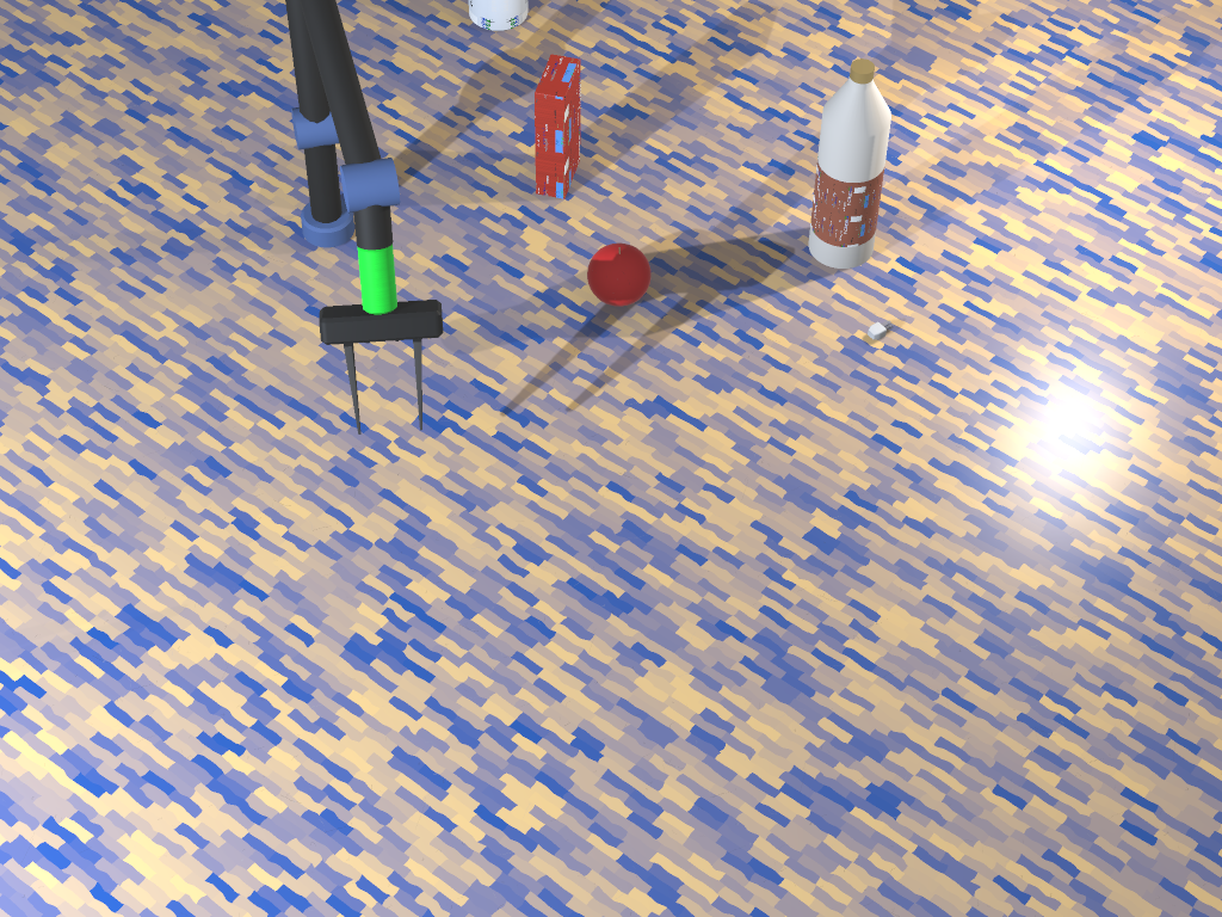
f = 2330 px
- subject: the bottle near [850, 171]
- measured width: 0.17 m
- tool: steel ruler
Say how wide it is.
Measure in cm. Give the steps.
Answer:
Real span: about 17.0 cm (given)
No estimate is needed, so the answer is 17.0 cm.
